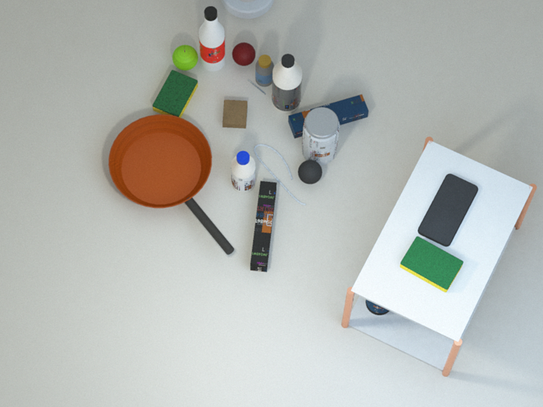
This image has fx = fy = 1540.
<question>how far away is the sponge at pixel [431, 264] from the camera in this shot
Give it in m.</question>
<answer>3.25</answer>
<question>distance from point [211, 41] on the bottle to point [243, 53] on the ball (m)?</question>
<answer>0.12</answer>
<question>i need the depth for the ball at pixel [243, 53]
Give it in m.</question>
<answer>3.66</answer>
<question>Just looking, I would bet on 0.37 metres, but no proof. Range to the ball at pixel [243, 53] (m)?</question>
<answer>3.66</answer>
